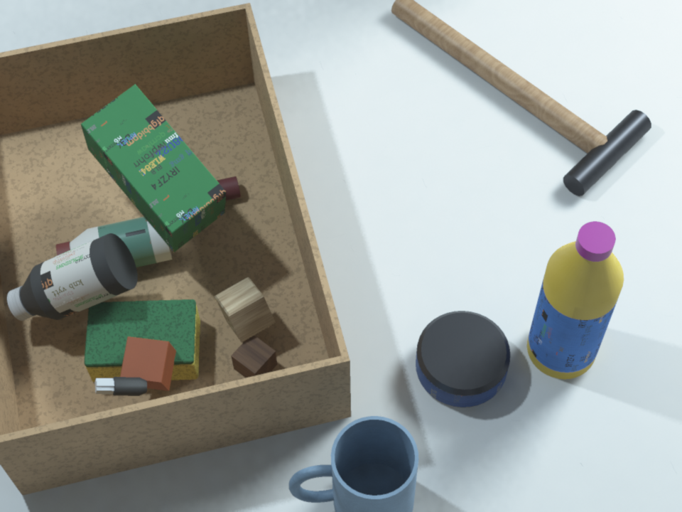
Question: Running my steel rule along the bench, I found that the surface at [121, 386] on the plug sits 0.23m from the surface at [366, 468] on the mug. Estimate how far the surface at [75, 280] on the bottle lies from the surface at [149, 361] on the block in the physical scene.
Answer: 0.102m

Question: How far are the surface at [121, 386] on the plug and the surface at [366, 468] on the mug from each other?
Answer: 0.23m

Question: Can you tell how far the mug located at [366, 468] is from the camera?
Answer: 1.112m

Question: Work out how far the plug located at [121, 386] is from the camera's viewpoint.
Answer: 1.068m

